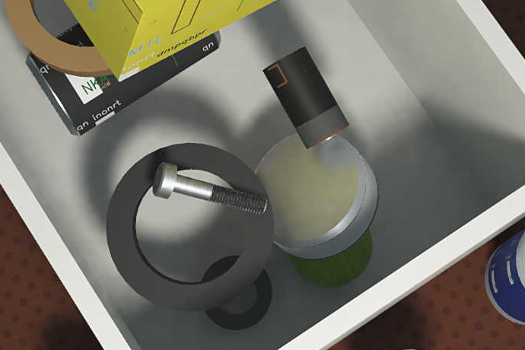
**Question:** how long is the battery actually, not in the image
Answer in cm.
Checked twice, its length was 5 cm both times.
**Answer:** 5 cm.

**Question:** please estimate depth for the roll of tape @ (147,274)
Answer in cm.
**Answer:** ~71.9 cm.

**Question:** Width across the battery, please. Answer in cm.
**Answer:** ~2.6 cm.

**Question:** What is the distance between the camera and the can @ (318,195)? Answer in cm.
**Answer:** ~73.5 cm.

